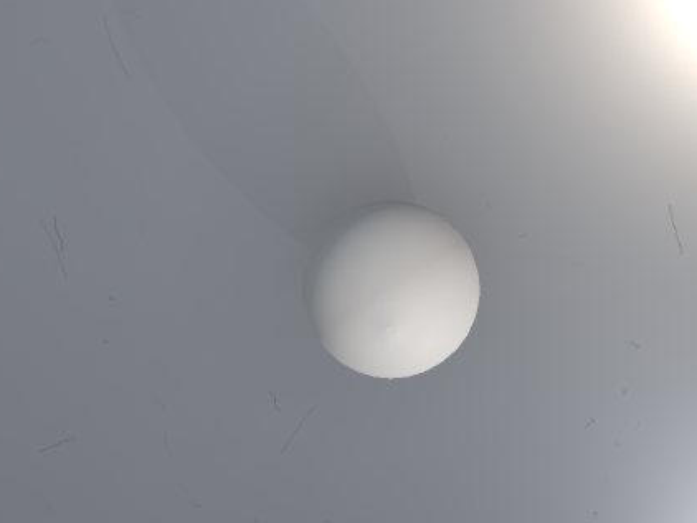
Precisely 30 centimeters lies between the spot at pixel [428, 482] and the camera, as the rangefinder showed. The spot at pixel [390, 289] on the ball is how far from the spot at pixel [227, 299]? 7.6 centimeters.
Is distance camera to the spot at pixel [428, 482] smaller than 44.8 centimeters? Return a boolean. True
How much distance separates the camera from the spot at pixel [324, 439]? 29.4 centimeters.
